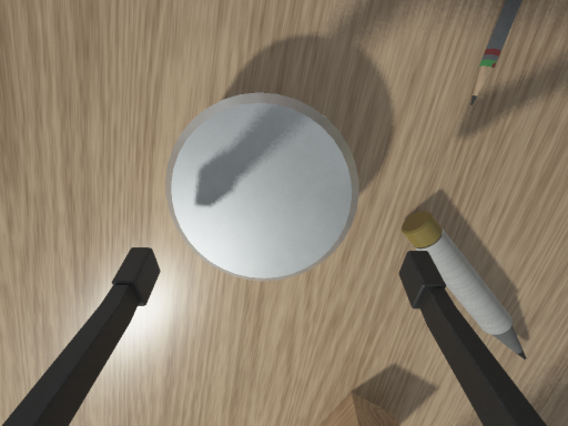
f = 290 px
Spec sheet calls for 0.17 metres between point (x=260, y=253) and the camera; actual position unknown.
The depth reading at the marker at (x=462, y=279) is 0.156 metres.
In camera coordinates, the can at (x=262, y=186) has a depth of 0.124 metres.
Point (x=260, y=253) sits 0.133 metres from the camera.
